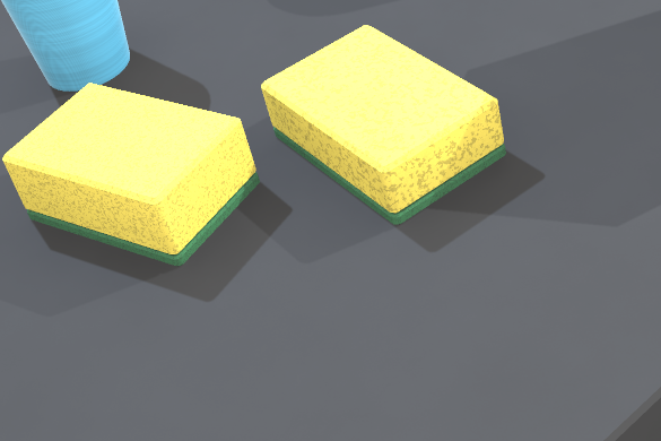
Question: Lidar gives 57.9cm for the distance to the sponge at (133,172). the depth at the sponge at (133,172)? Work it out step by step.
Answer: Distance from the camera = 57.9 cm (given)
There's nothing to calculate: the depth is 57.9 cm.
